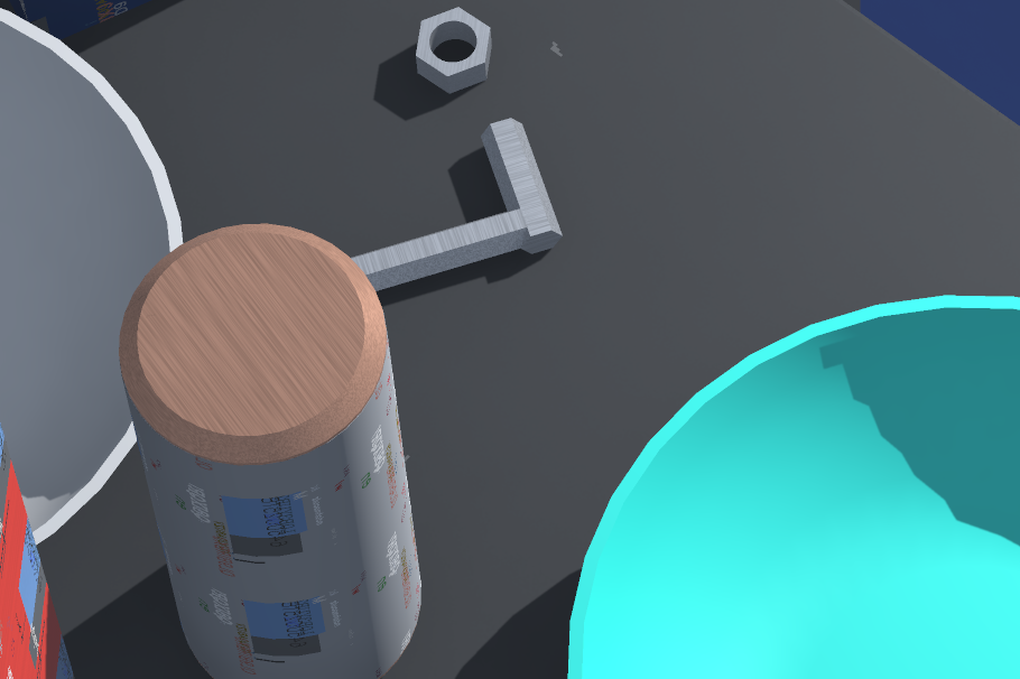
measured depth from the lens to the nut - 123 cm.
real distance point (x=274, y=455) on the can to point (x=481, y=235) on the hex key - 16.9 cm.
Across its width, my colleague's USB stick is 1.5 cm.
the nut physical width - 1.7 cm.
